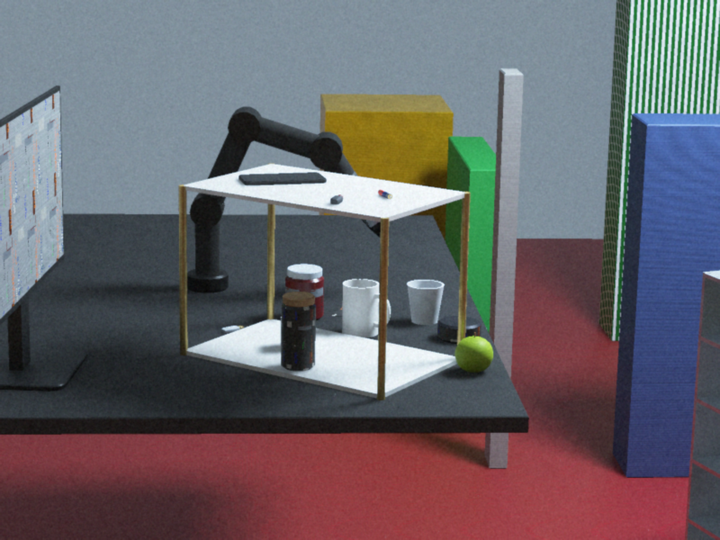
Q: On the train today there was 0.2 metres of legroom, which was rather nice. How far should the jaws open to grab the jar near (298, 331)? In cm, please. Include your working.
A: Depth ≈ 313.6 cm
Edges: (281, 331), (315, 331)
Size in the image = 315 - 281 = 34 px
Focal length ≈ 1740 px
Actual size = depth · size in the image / focal length = 313.6 · 34 / 1740 = 6.1 cm
